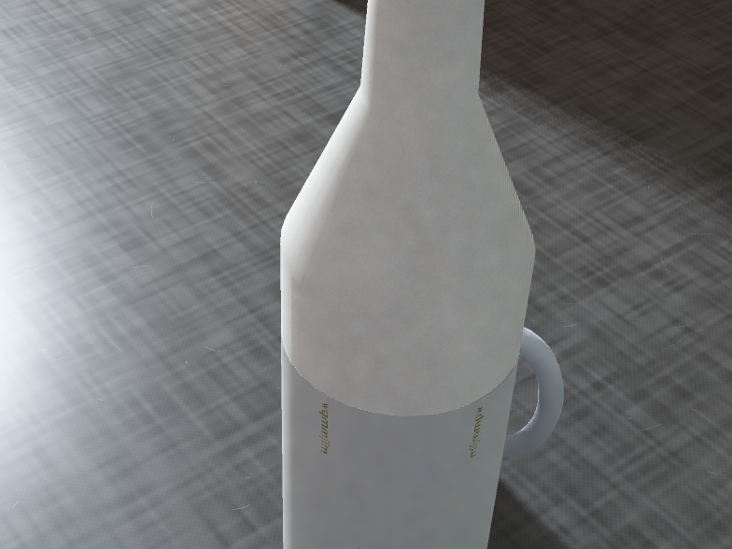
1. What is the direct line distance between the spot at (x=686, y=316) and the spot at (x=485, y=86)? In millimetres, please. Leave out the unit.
233
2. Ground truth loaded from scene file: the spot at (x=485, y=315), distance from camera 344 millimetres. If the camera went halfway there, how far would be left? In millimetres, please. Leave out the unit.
172
